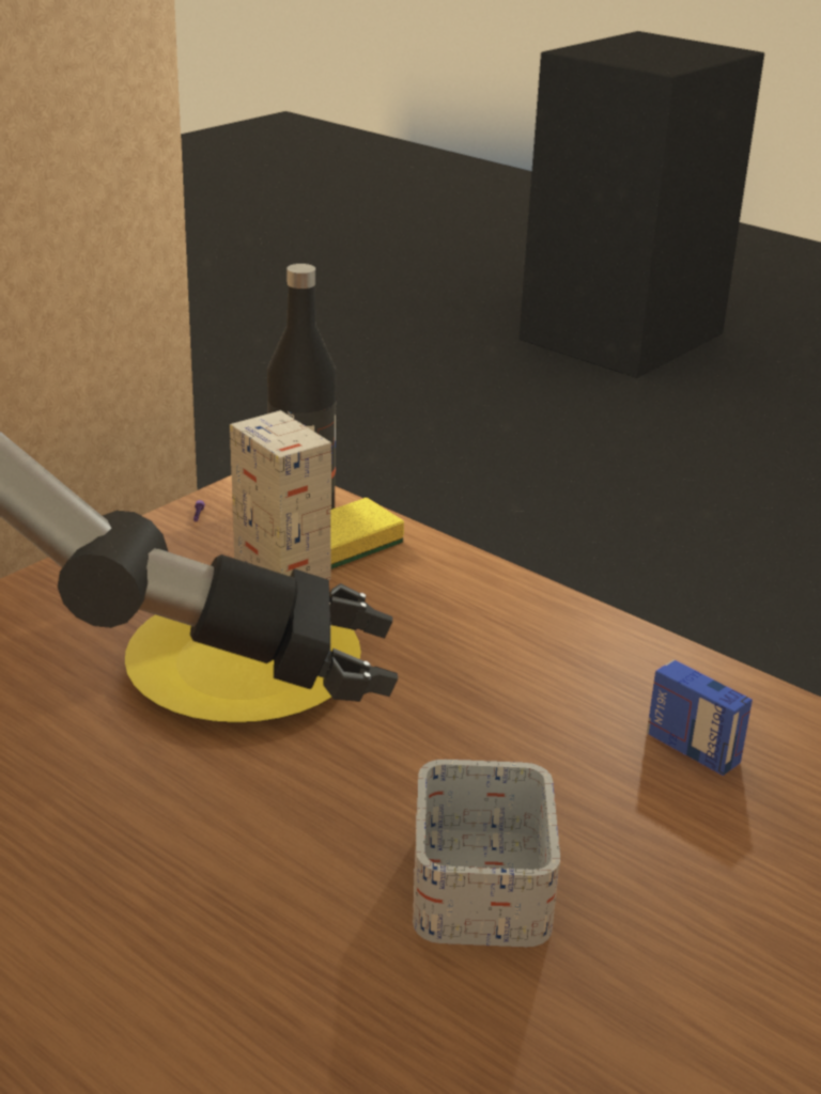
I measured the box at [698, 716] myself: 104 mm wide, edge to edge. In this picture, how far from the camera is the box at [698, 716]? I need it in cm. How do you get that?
Physical size = 10.4 cm (from the question)
Opposite edges: (652, 693), (744, 741)
Size in the image = √((744 − 652)² + (741 − 693)²) = 104 px
Focal length ≈ 1430 px
Depth = focal length × physical size / size in the image = 1430 × 10.4 / 104 = 143.0 cm
